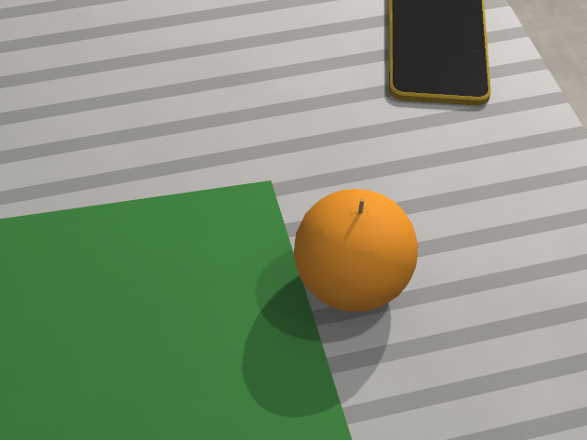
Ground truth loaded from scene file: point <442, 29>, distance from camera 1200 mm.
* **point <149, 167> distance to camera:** 1090 mm
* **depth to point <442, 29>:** 1200 mm
